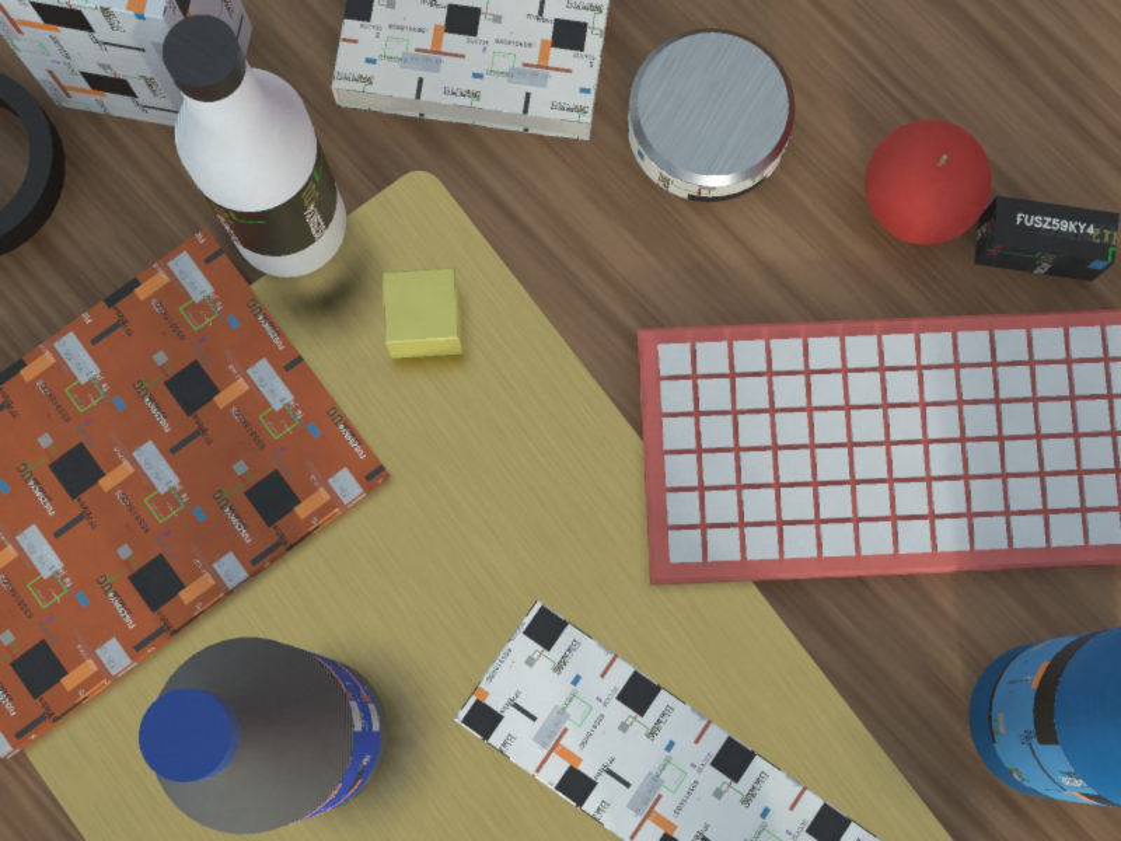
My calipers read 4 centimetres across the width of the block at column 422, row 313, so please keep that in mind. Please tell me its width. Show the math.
Physical span ≈ 4.0 cm (your figure)
No estimate is needed, so the answer is 4.0 cm.
